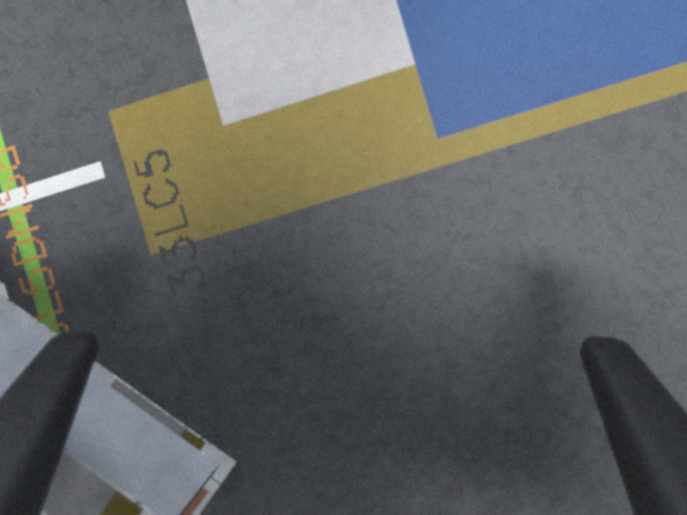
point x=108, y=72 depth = 133 mm
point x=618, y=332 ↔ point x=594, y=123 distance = 38 mm
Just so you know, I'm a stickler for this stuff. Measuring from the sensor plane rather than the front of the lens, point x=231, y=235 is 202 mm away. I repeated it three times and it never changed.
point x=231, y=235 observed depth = 202 mm
